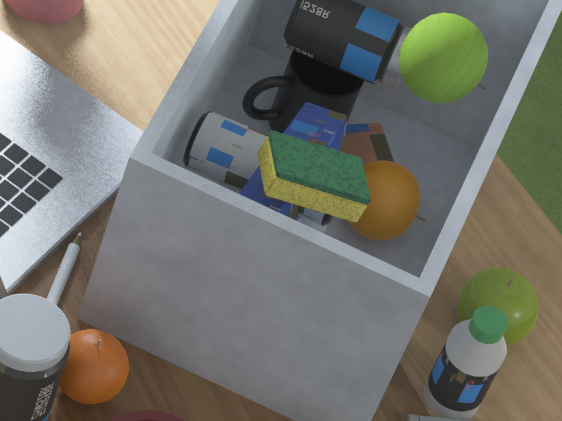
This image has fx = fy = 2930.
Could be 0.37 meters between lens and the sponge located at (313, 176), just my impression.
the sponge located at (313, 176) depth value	2.38 meters
